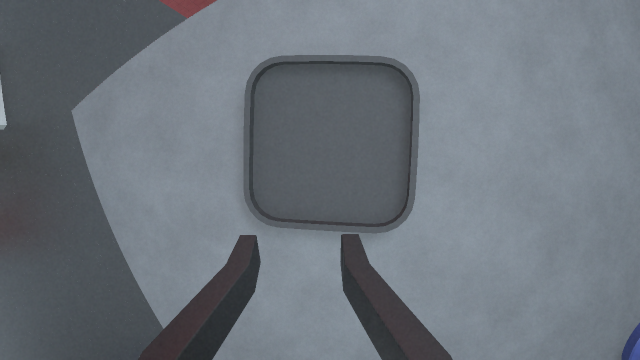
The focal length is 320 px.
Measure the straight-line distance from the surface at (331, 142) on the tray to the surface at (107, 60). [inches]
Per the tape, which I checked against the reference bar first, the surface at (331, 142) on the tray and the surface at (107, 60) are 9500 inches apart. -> It looks closer to 43.4 inches, so I'd double-check that 9500 inches.
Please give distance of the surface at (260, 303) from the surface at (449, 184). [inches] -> 7.9 inches.
